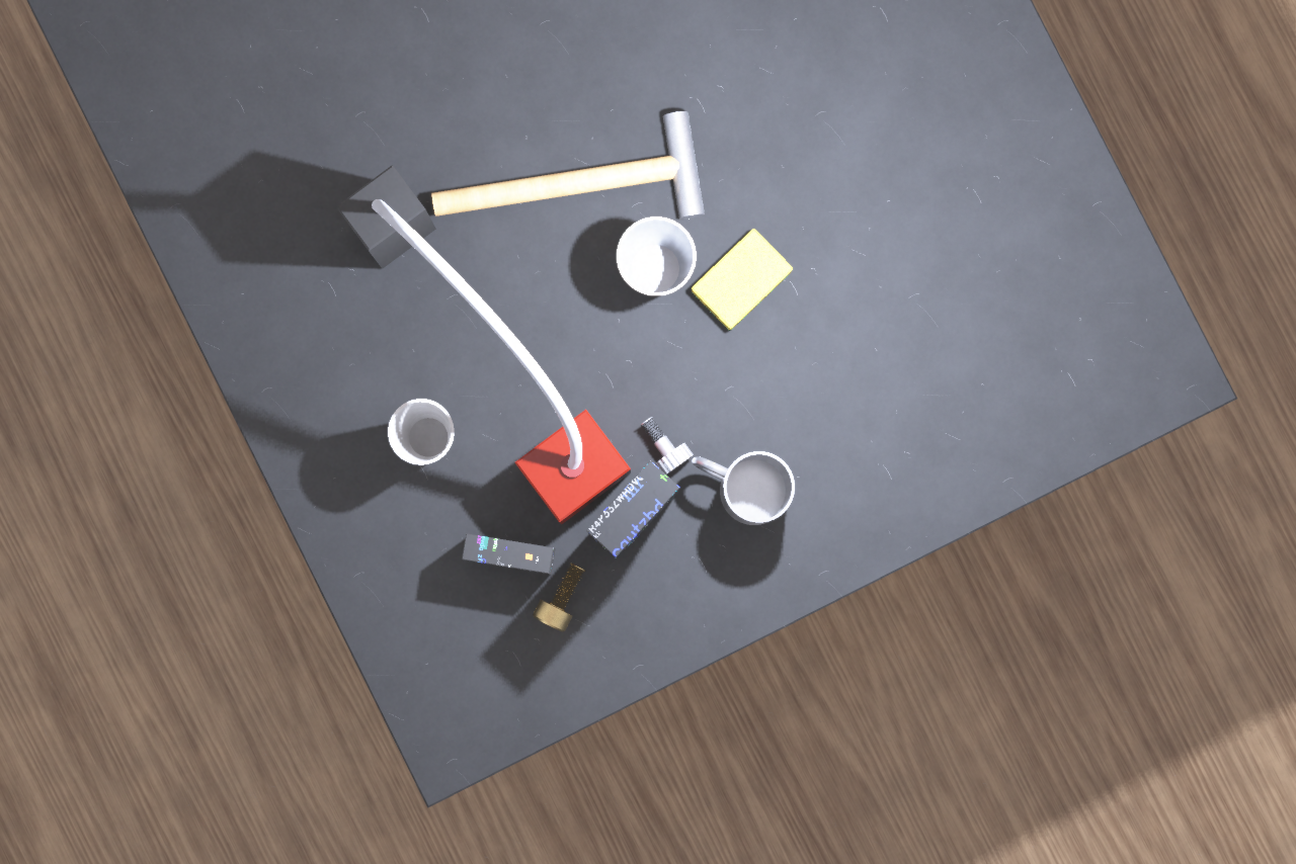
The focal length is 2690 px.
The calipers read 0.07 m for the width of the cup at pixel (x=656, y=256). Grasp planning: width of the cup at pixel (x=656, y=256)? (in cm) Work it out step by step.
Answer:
Physical span = 7.0 cm (your figure)
No estimate is needed, so the answer is 7.0 cm.
